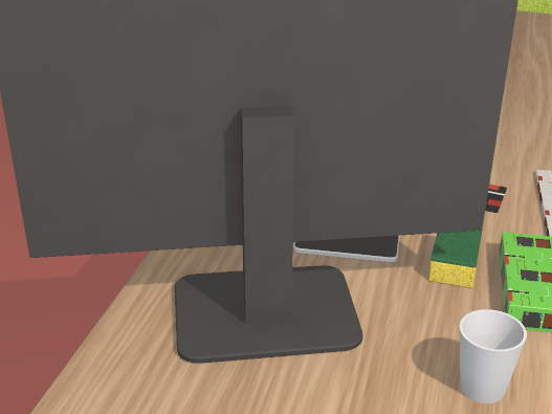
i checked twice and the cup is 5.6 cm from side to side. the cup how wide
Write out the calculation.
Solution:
True size ~ 5.6 cm (from the question)
So the width is 5.6 cm.
